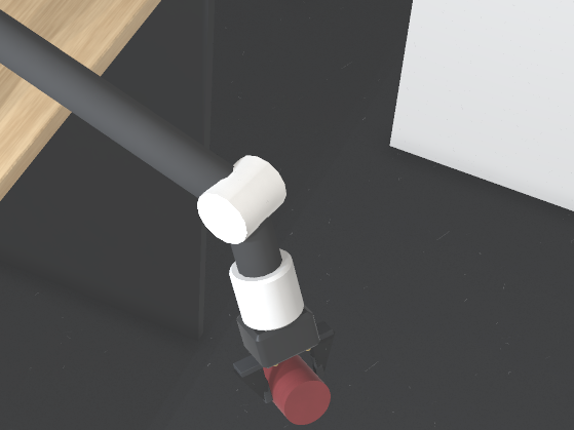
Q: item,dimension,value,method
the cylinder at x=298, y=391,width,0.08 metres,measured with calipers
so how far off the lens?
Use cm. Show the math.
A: Real span ≈ 8.0 cm (as stated)
Edge pixels: (276, 366), (319, 417)
Apparent span = √((319 - 276)² + (417 - 366)²) = 67 px
Focal length ≈ 1570 px
Distance = focal length × real span / apparent span = 1570 × 8.0 / 67 = 187.5 cm
